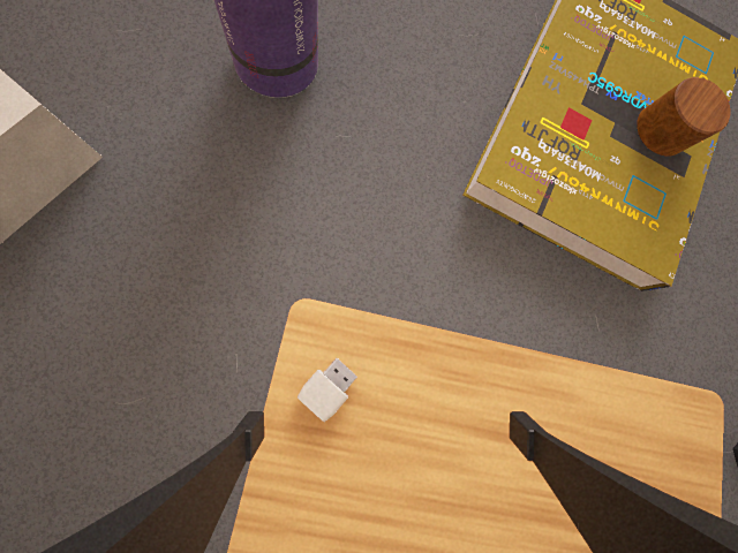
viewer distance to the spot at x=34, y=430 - 19.1 cm
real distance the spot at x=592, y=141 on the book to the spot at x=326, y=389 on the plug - 22.5 cm
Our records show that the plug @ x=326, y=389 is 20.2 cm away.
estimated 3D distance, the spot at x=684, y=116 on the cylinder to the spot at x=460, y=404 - 21.2 cm
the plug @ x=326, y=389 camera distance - 20.2 cm
